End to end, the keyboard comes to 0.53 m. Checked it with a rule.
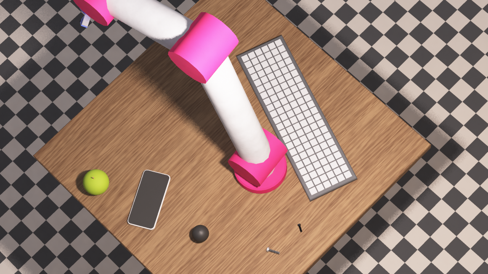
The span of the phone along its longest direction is 0.18 m.
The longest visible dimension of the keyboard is 0.53 m.
